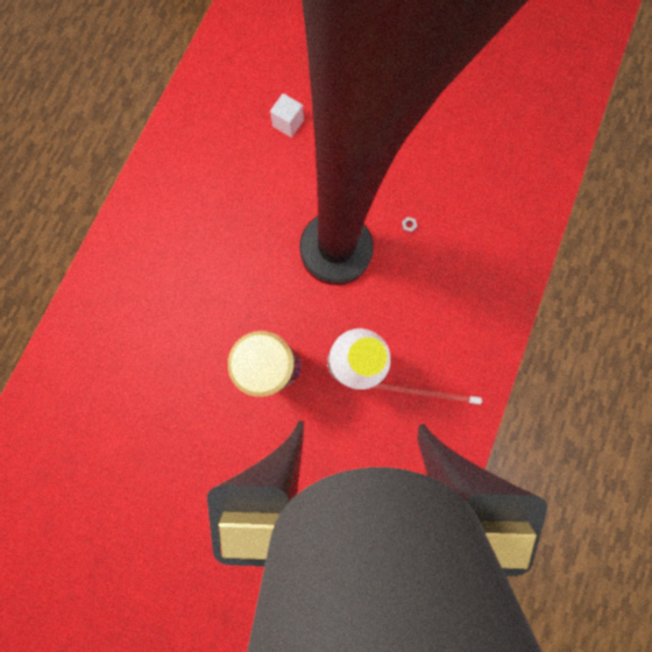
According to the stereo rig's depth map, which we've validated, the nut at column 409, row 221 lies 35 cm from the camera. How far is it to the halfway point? 17.5 cm
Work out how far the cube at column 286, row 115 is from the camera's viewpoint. 34.1 cm
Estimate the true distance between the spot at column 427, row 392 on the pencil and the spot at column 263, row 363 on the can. 17.6 cm
